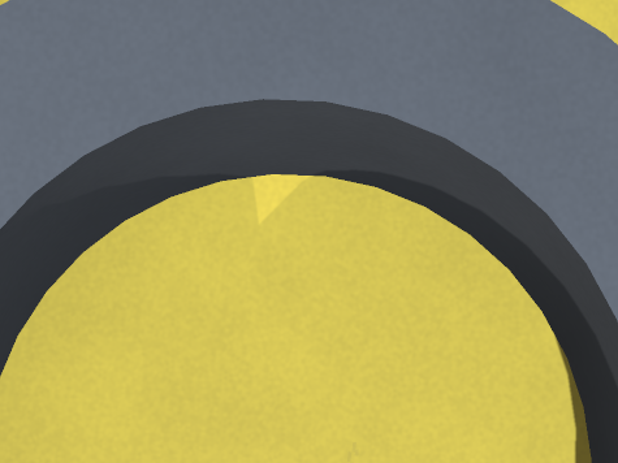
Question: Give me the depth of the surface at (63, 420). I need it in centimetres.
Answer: approximately 27.9 centimetres

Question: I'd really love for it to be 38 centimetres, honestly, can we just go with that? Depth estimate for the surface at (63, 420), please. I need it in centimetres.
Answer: approximately 27.9 centimetres

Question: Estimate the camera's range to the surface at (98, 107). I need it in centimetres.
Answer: approximately 23.6 centimetres

